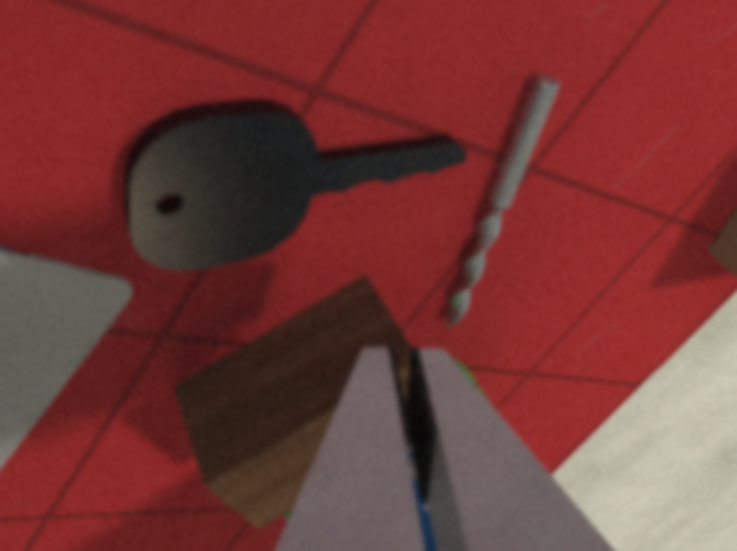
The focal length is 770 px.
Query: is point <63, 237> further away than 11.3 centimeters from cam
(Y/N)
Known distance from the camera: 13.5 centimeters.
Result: Y
